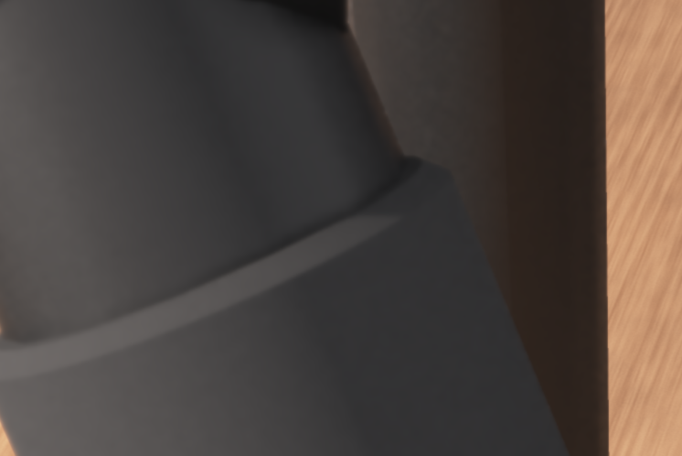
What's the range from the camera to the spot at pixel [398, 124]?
0.756 metres.

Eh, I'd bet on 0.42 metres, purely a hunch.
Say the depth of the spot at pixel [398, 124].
0.756 metres.

